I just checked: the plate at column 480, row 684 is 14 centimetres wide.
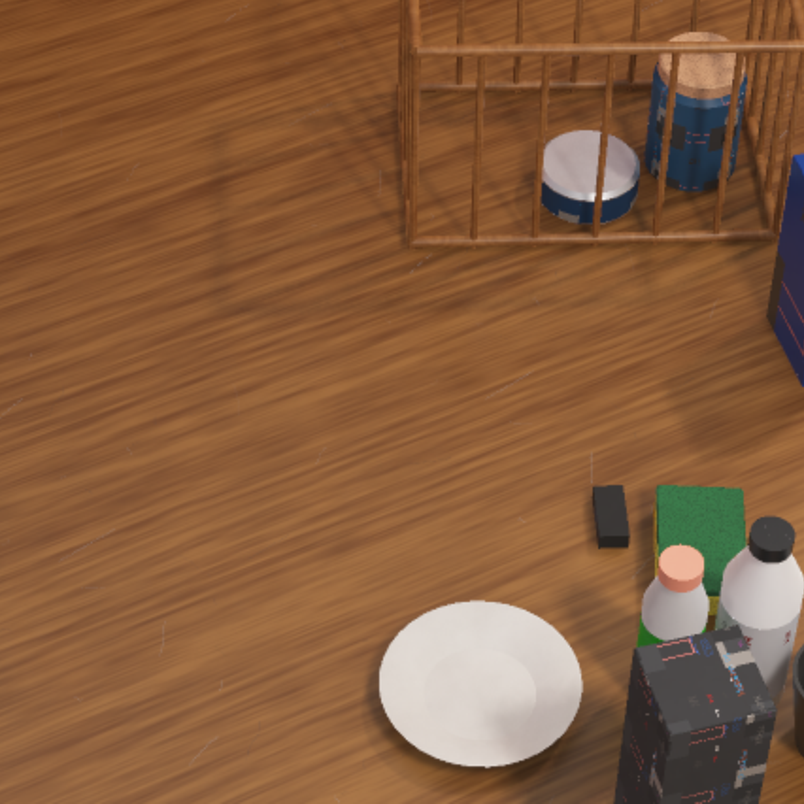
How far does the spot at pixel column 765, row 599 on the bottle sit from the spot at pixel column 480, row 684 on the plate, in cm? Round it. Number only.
22
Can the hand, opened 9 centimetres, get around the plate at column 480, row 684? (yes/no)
no
